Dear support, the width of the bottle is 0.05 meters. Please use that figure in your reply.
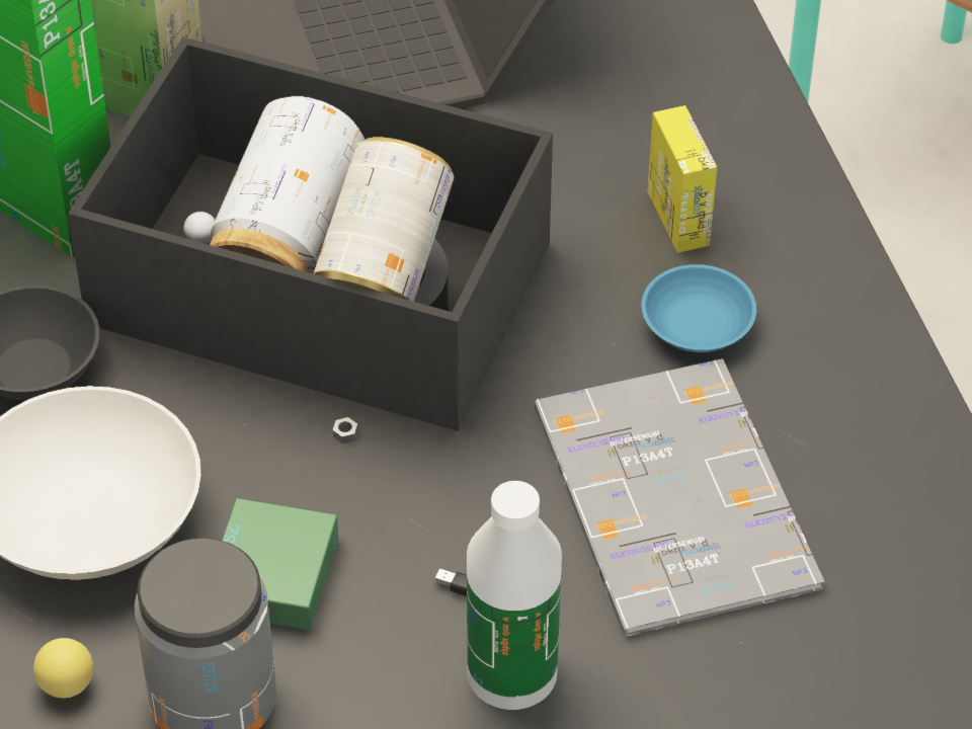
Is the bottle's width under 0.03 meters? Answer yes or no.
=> no
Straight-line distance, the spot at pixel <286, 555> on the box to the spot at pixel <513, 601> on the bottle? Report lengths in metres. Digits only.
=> 0.18
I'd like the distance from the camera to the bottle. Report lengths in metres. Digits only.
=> 1.47
